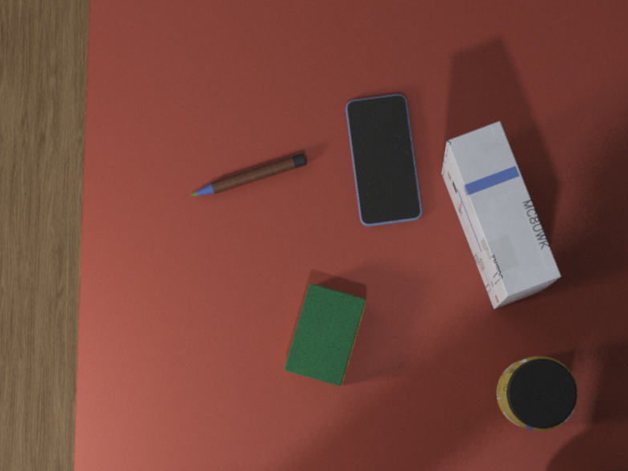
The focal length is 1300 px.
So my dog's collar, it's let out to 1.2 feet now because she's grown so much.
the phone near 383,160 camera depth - 4.8 feet
